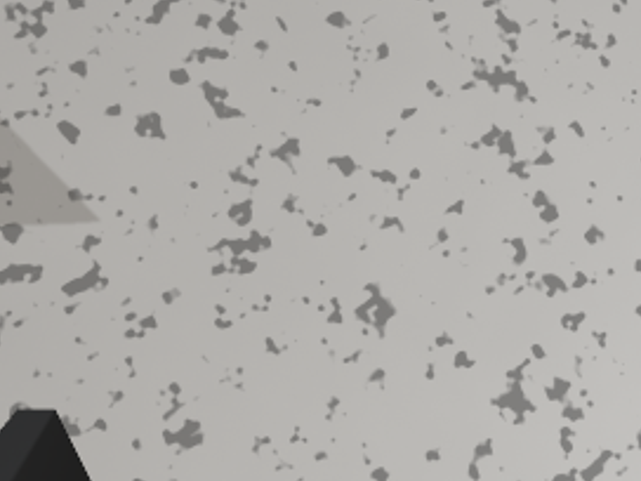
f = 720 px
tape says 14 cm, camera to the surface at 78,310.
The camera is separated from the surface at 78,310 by 14 cm.
